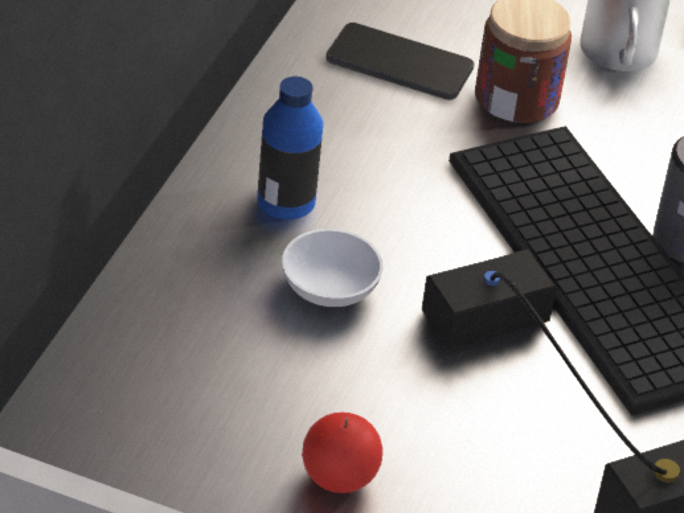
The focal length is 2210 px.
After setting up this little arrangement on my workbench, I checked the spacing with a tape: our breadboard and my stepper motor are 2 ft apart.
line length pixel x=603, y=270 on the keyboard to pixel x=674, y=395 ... 0.5 ft.
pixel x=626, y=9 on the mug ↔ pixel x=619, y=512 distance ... 2.2 ft.
